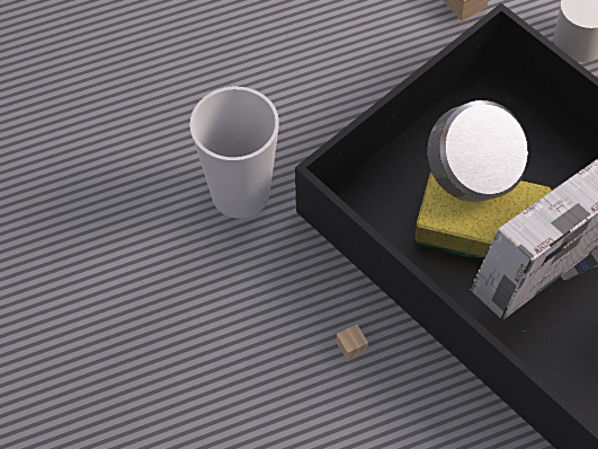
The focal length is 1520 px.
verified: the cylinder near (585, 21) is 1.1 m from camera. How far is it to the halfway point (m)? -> 0.55 m.
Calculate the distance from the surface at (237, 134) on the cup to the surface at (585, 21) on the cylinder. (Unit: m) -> 0.27 m.
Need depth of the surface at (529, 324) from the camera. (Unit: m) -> 1.02 m.
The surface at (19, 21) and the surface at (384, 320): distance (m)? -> 0.37 m.
